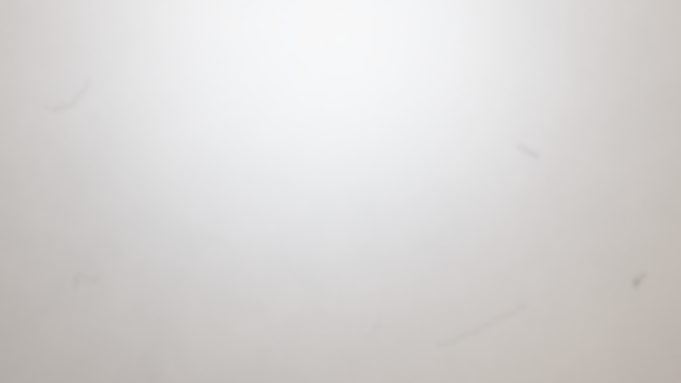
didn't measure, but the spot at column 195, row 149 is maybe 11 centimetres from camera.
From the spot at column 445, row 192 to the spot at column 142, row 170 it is 4 centimetres.
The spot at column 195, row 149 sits 13.6 centimetres from the camera.
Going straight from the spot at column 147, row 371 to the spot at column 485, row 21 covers 6.7 centimetres.
